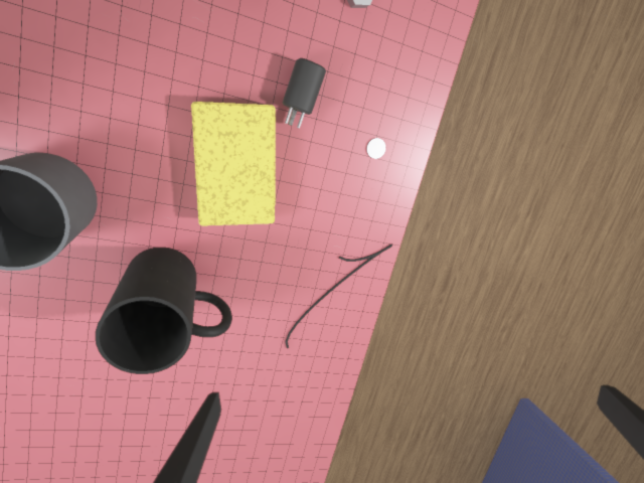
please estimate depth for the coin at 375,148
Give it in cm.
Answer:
42.3 centimeters
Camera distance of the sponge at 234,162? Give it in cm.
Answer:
36.4 centimeters
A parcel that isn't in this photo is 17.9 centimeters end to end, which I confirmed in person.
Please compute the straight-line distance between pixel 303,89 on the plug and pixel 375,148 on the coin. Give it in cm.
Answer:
10.9 centimeters
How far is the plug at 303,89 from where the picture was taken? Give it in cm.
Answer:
35.5 centimeters
